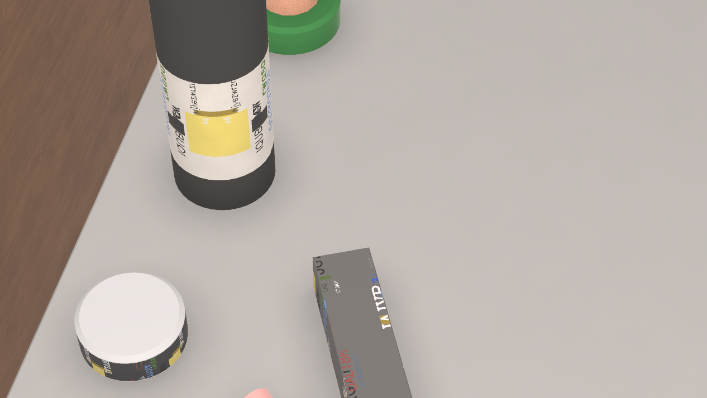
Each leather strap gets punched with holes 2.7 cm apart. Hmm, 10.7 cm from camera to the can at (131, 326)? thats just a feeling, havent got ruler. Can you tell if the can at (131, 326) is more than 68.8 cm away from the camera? yes
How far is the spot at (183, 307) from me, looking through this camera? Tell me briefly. The spot at (183, 307) sits 107.6 cm from the camera.
